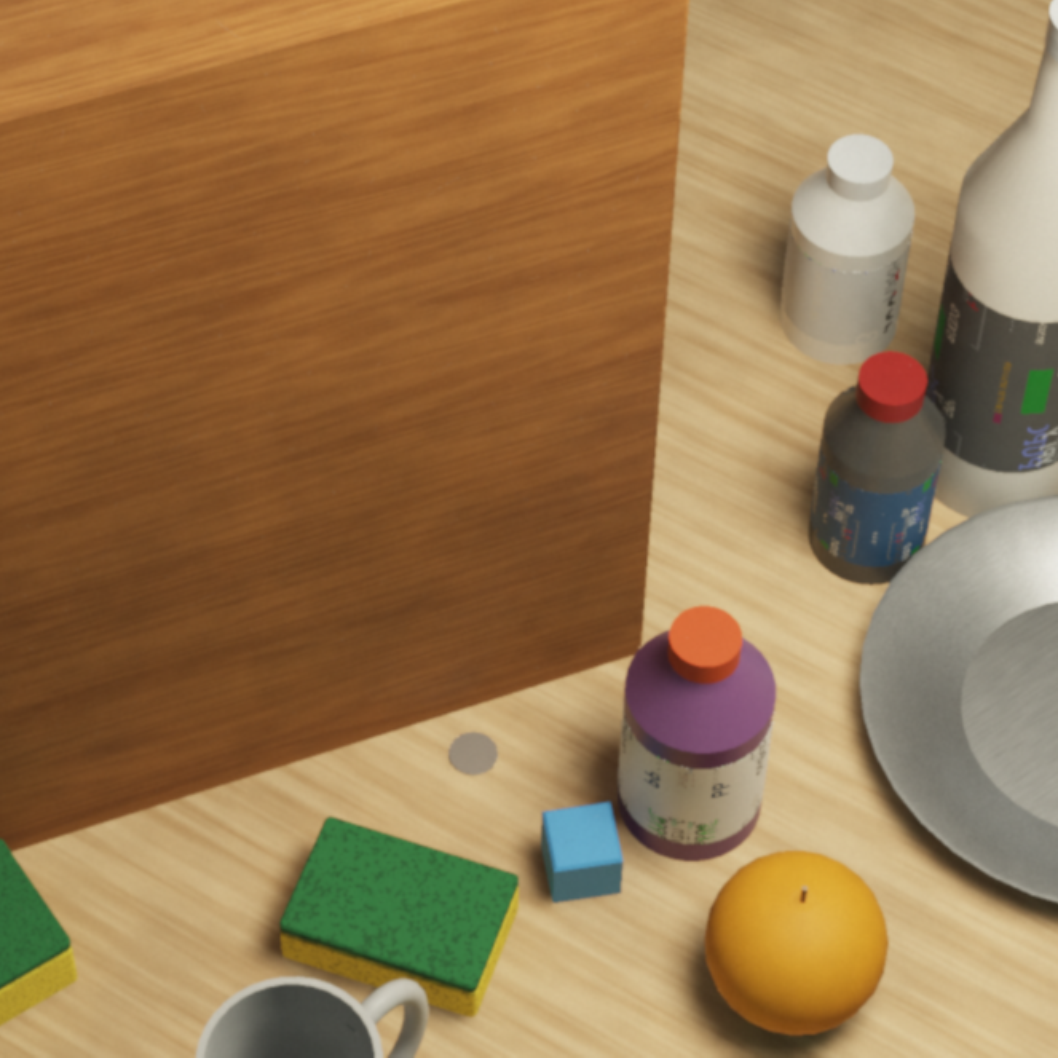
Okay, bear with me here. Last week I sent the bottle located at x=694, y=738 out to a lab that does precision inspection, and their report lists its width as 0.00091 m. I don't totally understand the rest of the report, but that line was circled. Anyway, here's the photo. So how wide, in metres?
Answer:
That 0.00091 m doesn't fit this picture. I'd estimate 0.06 m.
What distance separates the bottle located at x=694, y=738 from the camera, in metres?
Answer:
About 1.37 m
